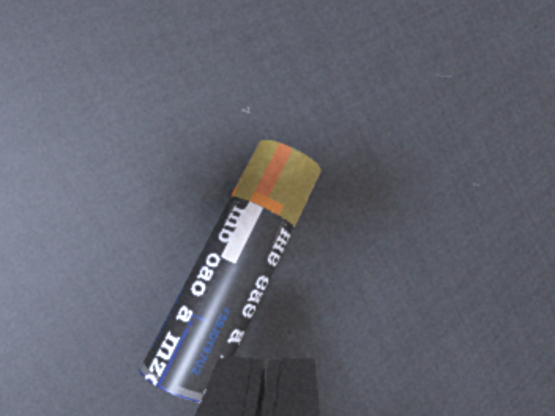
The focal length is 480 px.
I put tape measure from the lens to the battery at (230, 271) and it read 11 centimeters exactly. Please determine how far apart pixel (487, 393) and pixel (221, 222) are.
Roughly 10.2 centimeters.
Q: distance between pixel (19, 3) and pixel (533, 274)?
Roughly 16.8 centimeters.
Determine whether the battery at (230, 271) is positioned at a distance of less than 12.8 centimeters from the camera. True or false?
True.
